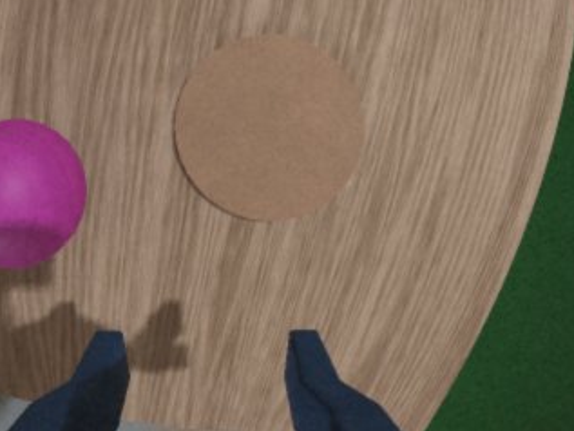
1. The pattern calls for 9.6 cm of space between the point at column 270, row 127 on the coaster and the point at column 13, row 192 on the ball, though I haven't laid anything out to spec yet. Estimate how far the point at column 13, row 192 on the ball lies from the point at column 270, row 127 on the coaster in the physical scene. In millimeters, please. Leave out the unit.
117
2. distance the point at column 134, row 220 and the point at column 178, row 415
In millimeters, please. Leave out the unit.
135
